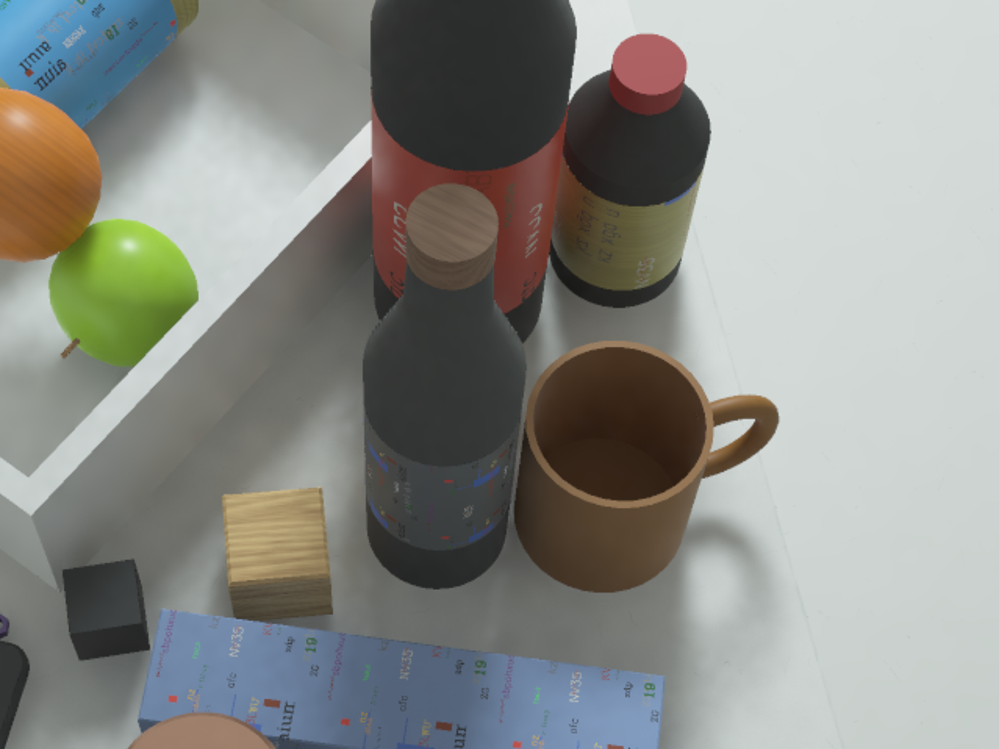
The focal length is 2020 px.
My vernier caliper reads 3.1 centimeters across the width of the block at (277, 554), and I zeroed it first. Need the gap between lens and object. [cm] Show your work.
Actual span = 3.1 cm (from the question)
Edges: (227, 559), (327, 550)
Span in the image = sqrt((327 - 227)^2 + (559 - 550)^2) = 100 px
Distance from the camera = focal length * actual span / span in the image = 2020 * 3.1 / 100 = 62.6 cm
